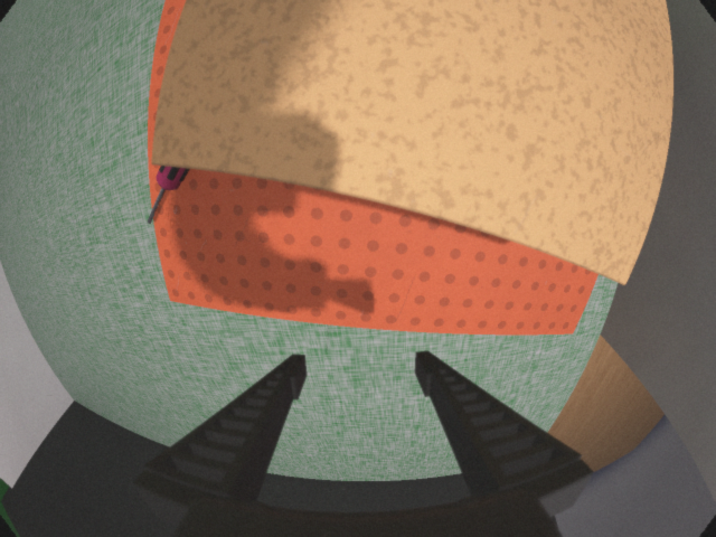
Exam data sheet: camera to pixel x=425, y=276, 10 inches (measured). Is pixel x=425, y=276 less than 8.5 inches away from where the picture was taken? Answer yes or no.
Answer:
no
